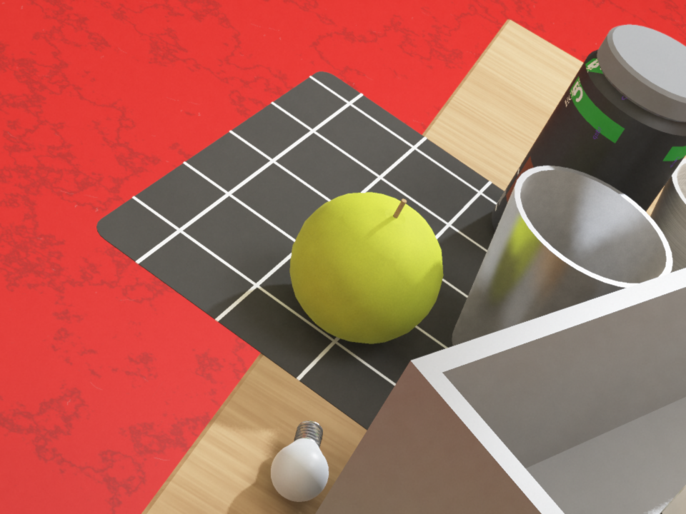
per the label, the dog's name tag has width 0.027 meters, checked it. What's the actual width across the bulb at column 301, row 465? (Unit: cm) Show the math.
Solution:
Depth ~ 61.0 cm
Endpoints: (283, 447), (326, 479)
Apparent size = sqrt((326 - 283)**2 + (479 - 447)**2) = 54 px
Focal length ~ 1450 px
True size = depth * apparent size / focal length = 61.0 * 54 / 1450 = 2.3 cm
